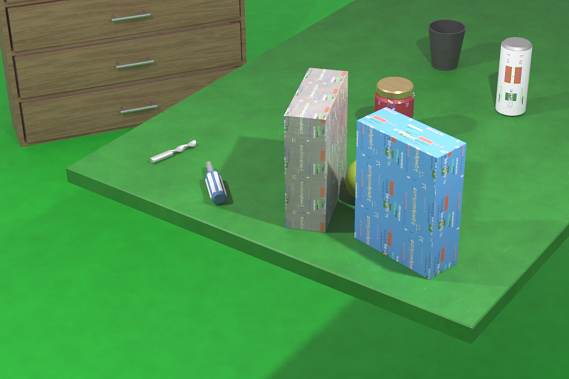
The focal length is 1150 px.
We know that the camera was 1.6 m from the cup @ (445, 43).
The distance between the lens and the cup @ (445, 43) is 1.6 m.
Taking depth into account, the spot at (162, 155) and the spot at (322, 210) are 0.25 m apart.
